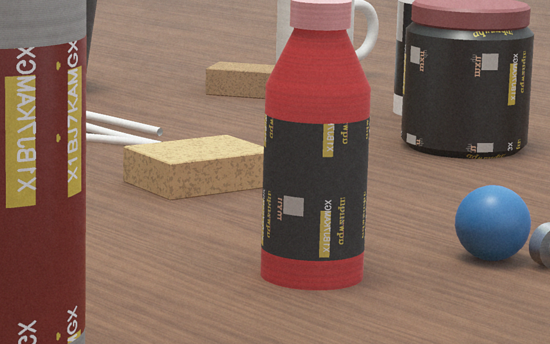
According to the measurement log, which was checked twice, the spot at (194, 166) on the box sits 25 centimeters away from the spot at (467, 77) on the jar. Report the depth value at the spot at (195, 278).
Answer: The camera is 91.2 centimeters from the spot at (195, 278).
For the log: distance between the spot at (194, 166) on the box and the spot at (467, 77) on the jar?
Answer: The answer is 25 centimeters.
